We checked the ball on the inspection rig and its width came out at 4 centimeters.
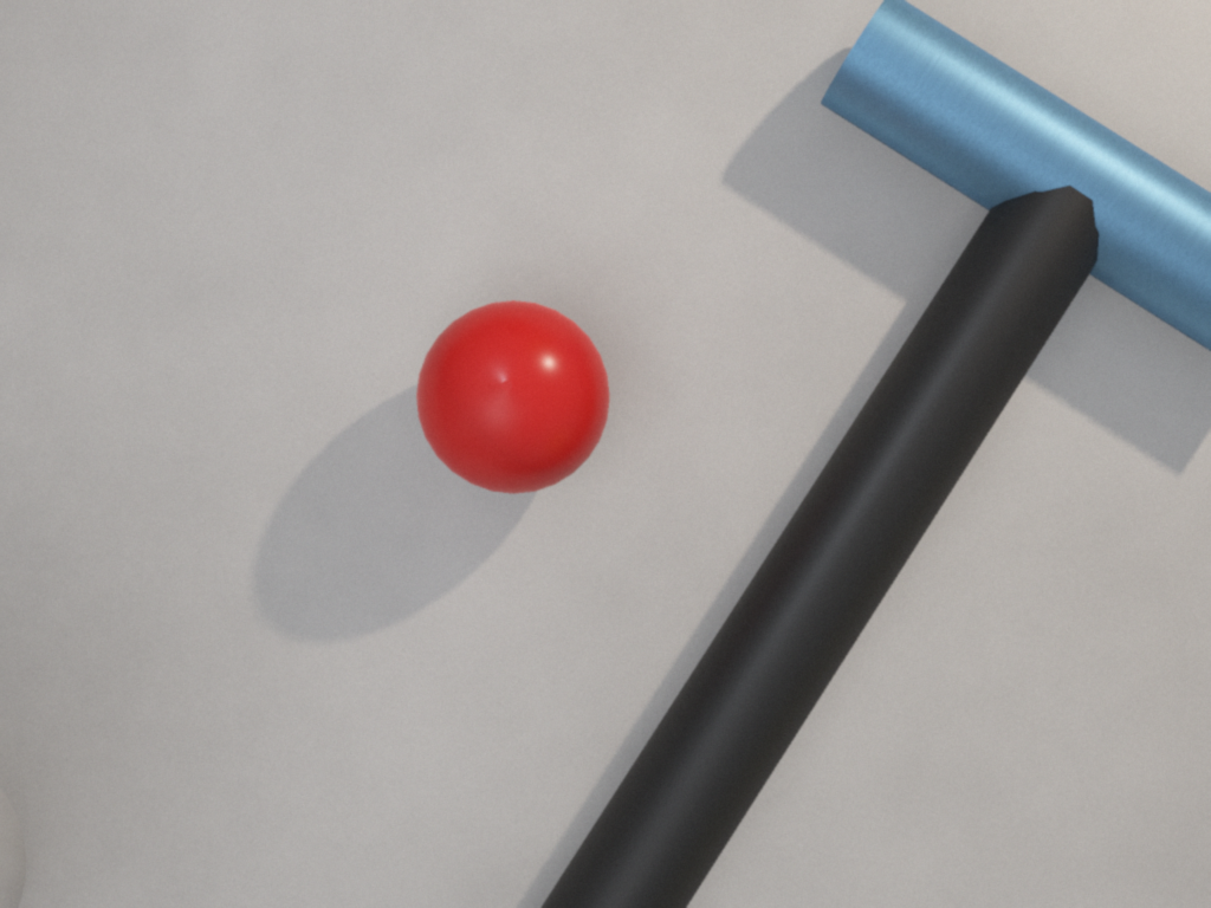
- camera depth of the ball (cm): 29
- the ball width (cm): 4
